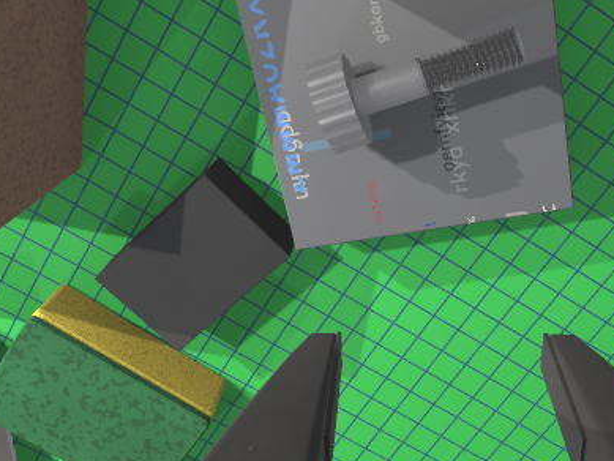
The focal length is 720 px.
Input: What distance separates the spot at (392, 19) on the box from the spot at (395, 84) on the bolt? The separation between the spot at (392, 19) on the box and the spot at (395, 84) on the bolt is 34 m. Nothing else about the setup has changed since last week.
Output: It looks closer to 34mm, so I'd double-check that 34 m.
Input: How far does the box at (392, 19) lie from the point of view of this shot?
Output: 295mm.
